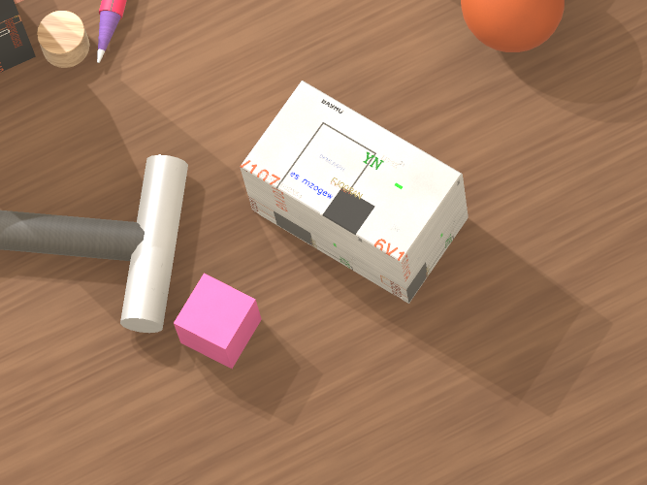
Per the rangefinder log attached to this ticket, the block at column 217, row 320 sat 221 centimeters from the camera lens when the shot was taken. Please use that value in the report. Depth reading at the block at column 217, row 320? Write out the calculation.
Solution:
Distance from the camera = 221.0 cm (as stated)
So the depth is 221.0 cm.
